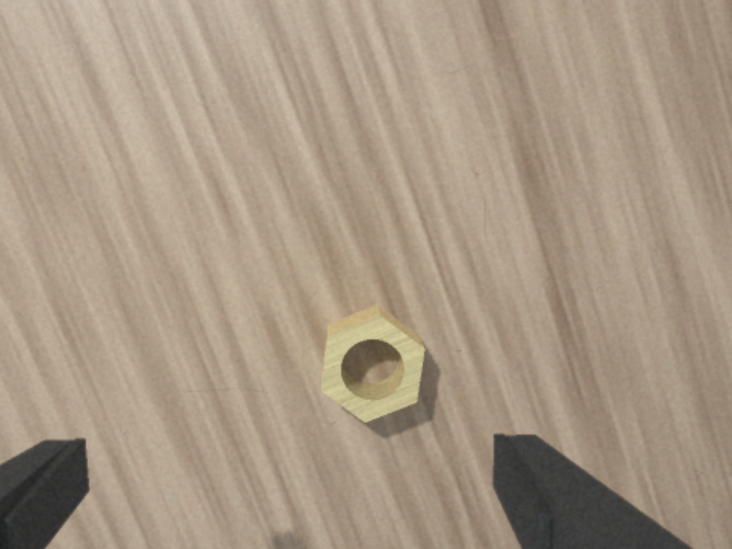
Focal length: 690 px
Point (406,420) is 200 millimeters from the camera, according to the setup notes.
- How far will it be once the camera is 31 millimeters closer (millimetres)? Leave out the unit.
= 169
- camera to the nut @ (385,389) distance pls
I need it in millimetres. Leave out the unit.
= 189
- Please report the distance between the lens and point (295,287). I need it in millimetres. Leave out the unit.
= 192
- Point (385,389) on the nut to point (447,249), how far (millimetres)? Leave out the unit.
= 42
